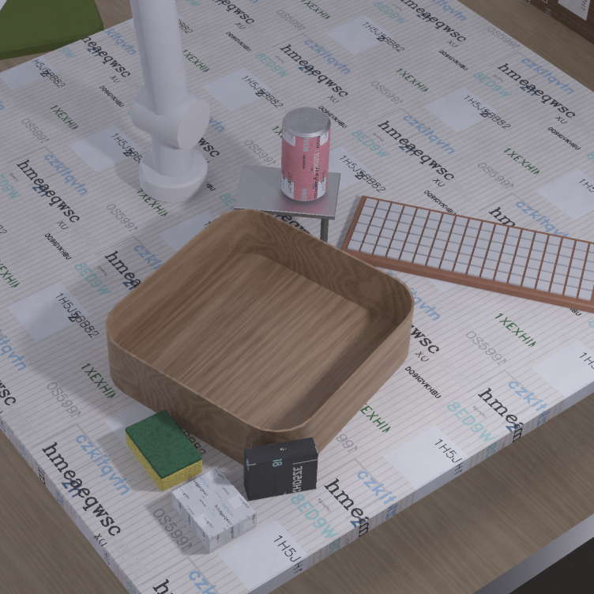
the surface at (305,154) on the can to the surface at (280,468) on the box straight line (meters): 0.47
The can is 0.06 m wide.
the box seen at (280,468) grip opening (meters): 0.08
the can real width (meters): 0.06
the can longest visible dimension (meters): 0.12
